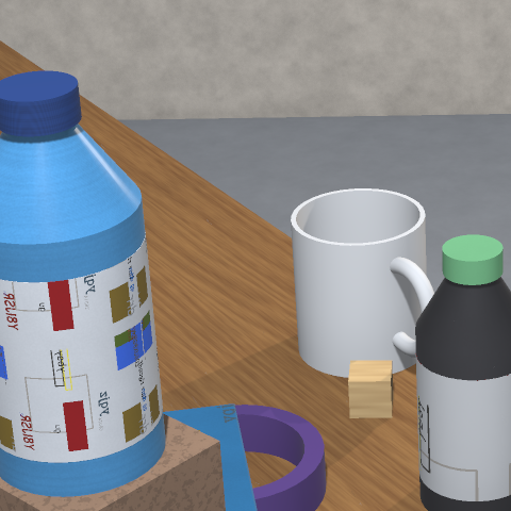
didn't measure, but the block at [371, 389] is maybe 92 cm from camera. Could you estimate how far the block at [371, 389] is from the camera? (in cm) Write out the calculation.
Real size ≈ 2.5 cm
Opposite edges: (348, 389), (392, 389)
Apparent size = 392 - 348 = 44 px
Focal length ≈ 1880 px
Distance = focal length * real size / apparent size = 1880 * 2.5 / 44 = 106.8 cm
